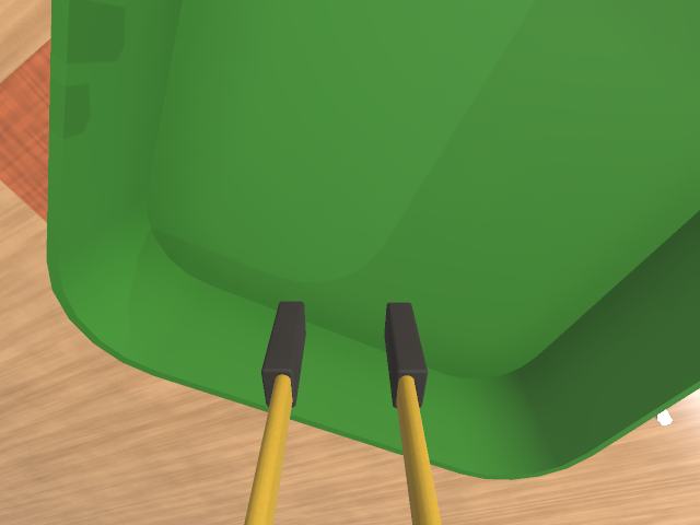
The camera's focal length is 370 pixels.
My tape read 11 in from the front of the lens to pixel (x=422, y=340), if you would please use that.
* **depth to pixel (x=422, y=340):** 11 in
